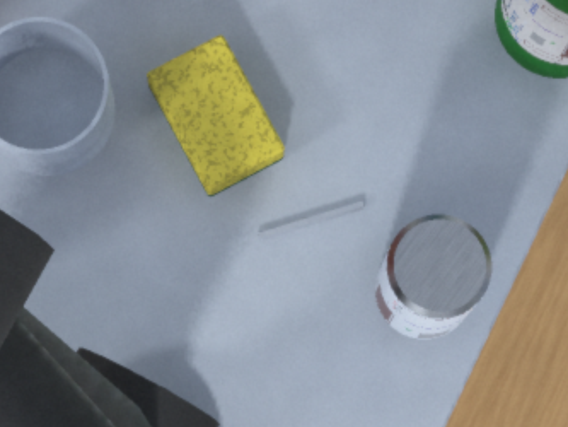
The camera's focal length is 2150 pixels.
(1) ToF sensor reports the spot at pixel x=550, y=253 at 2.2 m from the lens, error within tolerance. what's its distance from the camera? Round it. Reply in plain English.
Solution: It's 2.2 m.
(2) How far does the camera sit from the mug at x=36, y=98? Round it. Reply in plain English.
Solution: 1.45 m from the camera.
